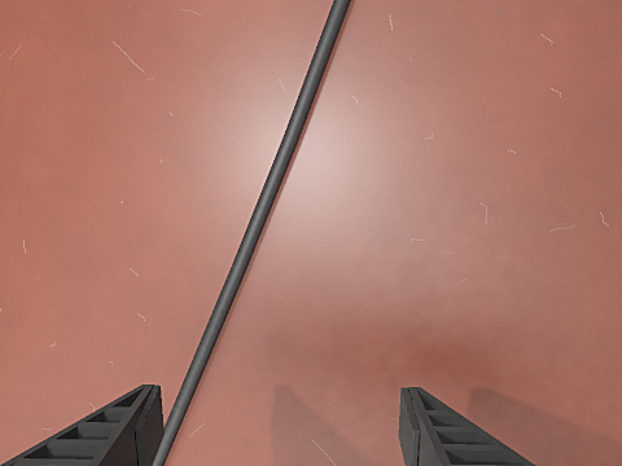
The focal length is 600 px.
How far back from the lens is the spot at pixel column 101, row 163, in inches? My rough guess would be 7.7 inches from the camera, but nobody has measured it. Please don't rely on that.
9.5 inches

